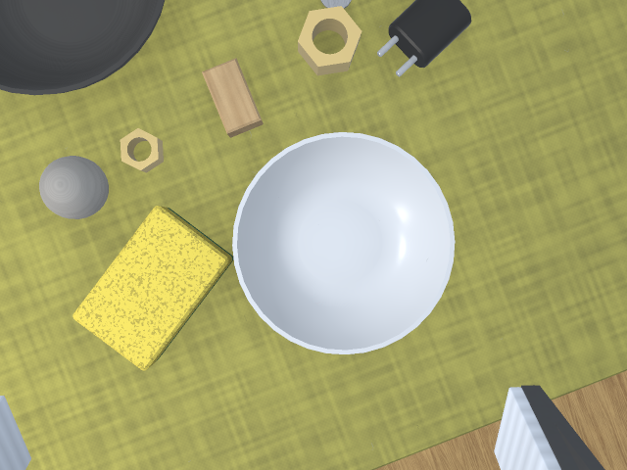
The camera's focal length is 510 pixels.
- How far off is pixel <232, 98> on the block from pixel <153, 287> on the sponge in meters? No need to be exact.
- around 0.14 metres
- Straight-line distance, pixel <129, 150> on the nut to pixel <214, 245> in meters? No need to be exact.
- around 0.09 metres
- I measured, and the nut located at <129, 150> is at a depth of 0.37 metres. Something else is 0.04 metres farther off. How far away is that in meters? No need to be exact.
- 0.41 metres
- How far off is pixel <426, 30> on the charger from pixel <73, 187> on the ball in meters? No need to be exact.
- around 0.26 metres
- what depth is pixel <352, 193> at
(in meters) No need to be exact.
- around 0.38 metres
